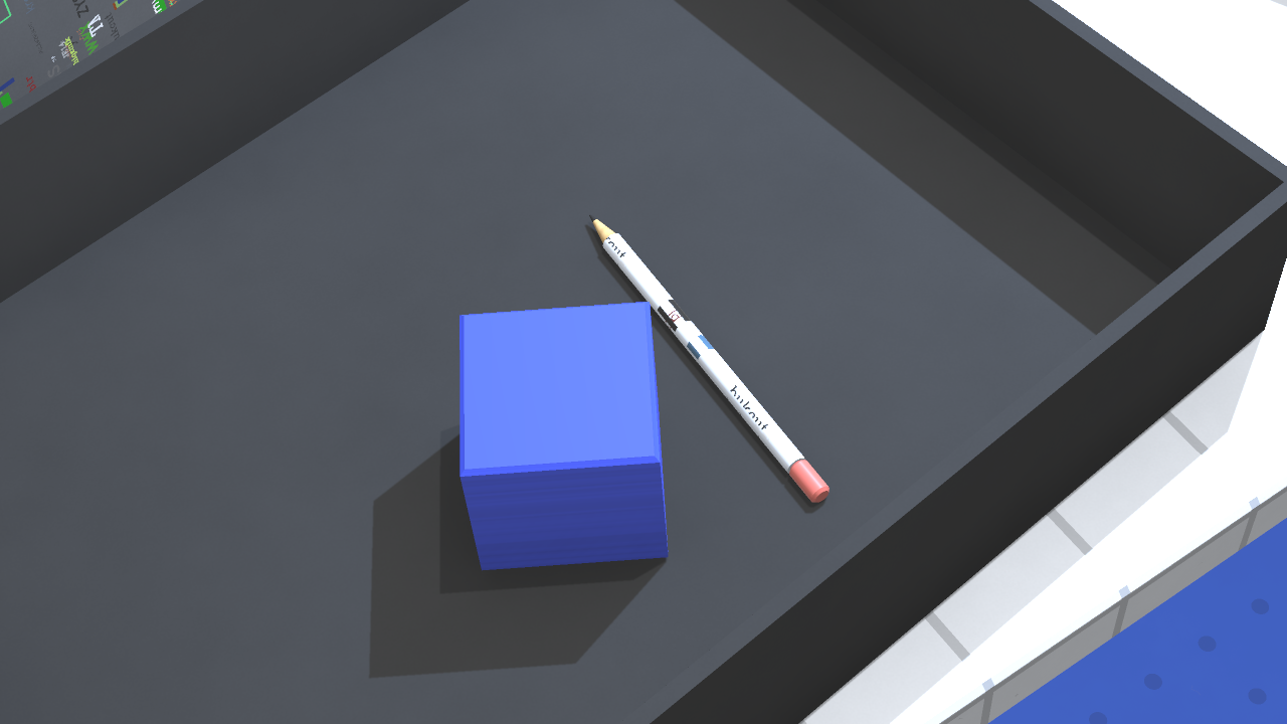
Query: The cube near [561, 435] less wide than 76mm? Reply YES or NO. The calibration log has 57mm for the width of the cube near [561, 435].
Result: YES.
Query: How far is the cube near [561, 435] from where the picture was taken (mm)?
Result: 629mm.
